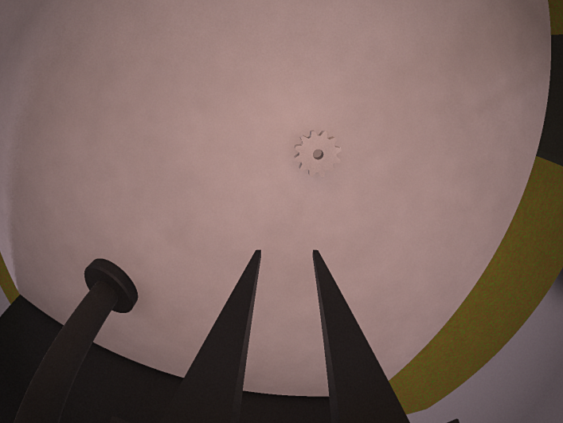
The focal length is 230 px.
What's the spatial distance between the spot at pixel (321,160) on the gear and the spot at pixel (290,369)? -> approx. 14.1 inches
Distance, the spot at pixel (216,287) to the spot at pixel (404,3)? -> approx. 14.5 inches
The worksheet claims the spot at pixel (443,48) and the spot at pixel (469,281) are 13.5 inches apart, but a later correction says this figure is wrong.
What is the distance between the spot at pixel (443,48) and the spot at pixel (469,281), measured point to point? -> approx. 13 inches
